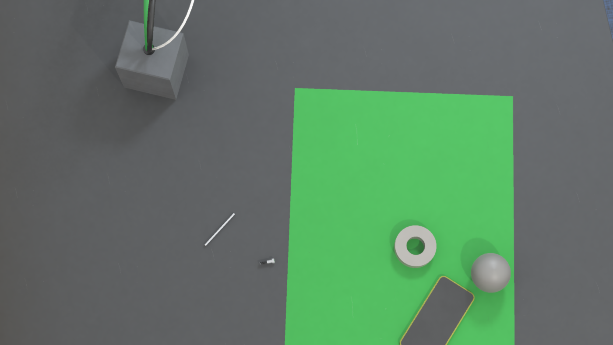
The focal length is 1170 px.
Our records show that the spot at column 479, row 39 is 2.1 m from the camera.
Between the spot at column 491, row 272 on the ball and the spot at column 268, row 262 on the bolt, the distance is 0.38 m.
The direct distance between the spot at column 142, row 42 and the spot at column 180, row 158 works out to 0.22 m.
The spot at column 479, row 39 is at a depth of 2.1 m.
